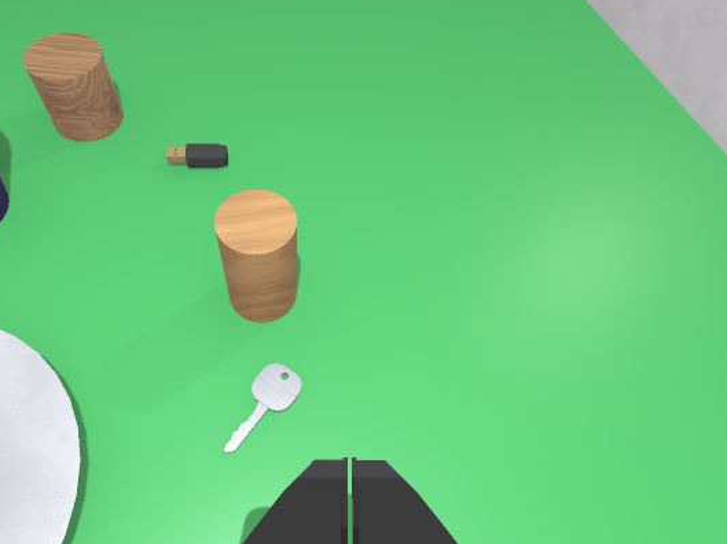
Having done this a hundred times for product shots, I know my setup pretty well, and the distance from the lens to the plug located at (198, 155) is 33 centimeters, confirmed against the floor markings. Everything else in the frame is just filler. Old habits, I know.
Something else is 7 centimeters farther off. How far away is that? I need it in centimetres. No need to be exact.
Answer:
40 centimeters
